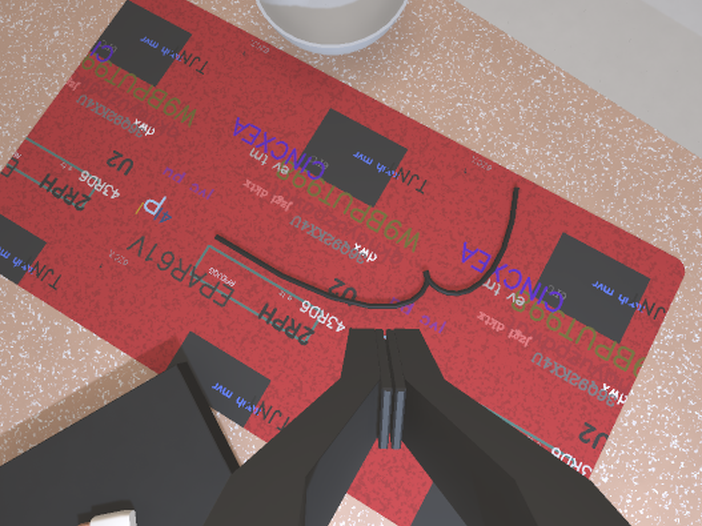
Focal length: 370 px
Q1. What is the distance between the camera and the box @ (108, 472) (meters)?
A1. 0.291 metres

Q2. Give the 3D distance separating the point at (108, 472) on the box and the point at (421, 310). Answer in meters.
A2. 0.289 metres

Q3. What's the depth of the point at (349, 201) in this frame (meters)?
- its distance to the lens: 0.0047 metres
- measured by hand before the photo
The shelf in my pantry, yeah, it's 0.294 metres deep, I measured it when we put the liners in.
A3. Roughly 0.349 metres. The 0.0047 metres figure must have the wrong number or unit.

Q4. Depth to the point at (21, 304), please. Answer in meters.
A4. 0.336 metres

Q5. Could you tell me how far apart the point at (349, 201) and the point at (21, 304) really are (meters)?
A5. 0.315 metres

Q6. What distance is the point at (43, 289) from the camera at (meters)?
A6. 0.338 metres

